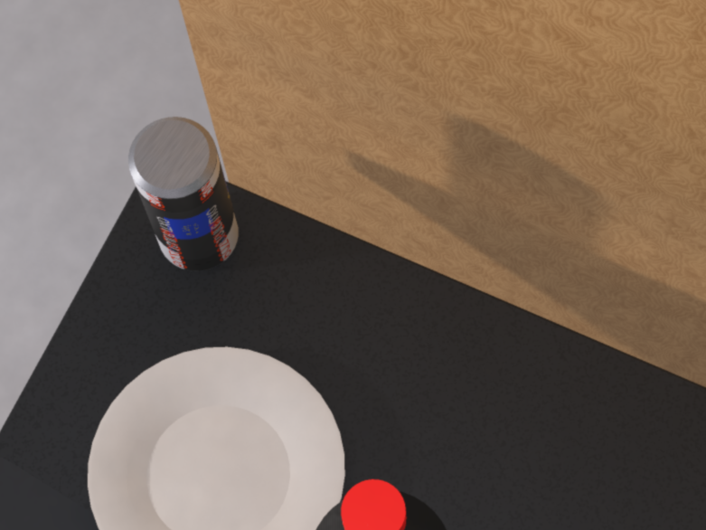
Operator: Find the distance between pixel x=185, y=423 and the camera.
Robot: 47 inches
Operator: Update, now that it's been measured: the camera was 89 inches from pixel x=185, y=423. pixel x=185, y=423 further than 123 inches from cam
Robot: no
